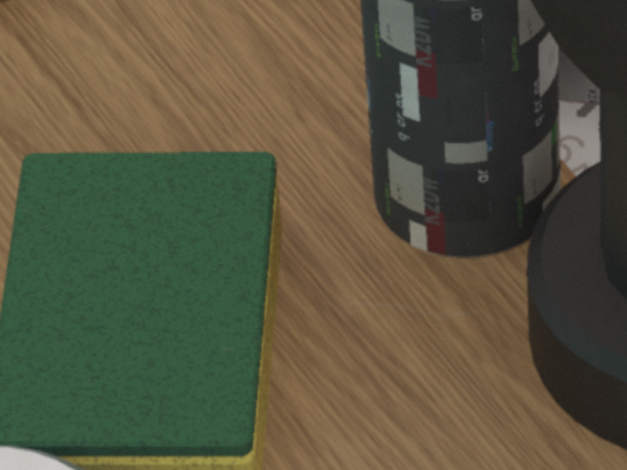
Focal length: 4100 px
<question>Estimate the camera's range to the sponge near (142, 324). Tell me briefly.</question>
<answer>The camera is 110 centimetres from the sponge near (142, 324).</answer>
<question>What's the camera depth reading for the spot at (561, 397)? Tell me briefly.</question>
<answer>The spot at (561, 397) sits about 110.2 centimetres away.</answer>
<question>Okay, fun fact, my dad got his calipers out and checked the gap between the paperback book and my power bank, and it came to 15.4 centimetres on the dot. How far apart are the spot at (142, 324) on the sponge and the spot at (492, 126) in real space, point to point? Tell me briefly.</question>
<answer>Around 10.9 centimetres.</answer>
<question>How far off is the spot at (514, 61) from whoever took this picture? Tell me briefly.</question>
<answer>Close to 109.8 centimetres.</answer>
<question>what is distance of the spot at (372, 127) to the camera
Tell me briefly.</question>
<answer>About 113.5 centimetres.</answer>
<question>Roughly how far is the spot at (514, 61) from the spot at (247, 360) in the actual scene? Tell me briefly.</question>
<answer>Around 10.7 centimetres.</answer>
